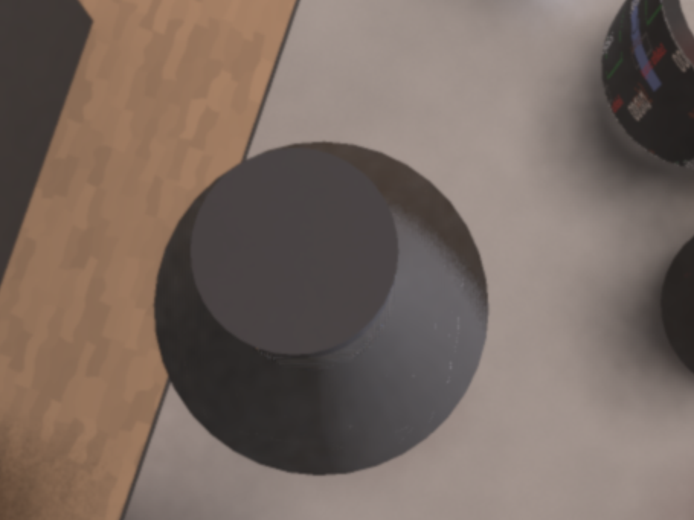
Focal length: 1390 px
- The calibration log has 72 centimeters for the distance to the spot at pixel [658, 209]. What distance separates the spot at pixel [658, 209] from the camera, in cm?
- 72 centimeters.
